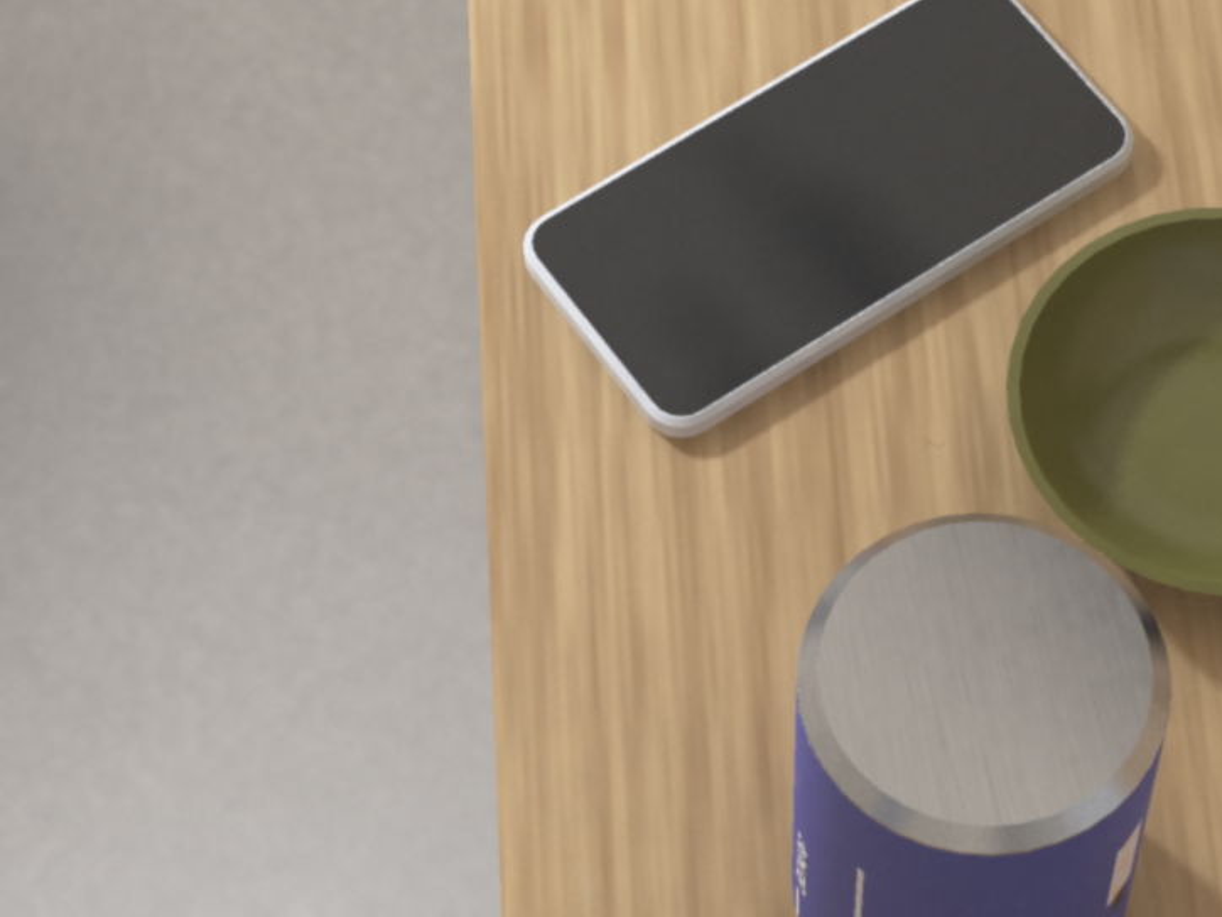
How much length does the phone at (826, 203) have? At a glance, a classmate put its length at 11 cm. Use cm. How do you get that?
Distance from the camera ≈ 93.0 cm
Edges: (588, 345), (1062, 52)
Span in the image = √((1062 - 588)² + (345 - 52)²) = 557 px
Focal length ≈ 3840 px
Physical span = distance from the camera × span in the image / focal length = 93.0 × 557 / 3840 = 13.5 cm
